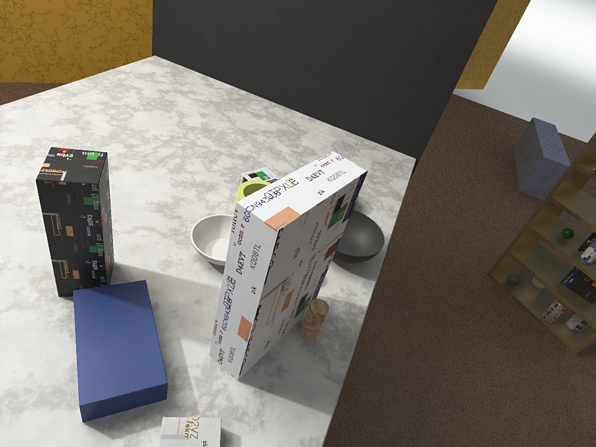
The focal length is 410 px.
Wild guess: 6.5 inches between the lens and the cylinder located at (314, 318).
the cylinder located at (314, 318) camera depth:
24.5 inches
